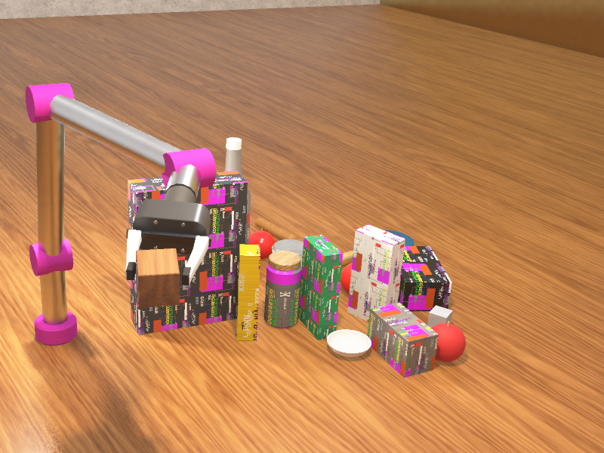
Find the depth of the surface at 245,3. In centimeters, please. 507.8
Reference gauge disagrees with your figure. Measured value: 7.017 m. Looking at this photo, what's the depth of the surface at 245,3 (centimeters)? 701.7
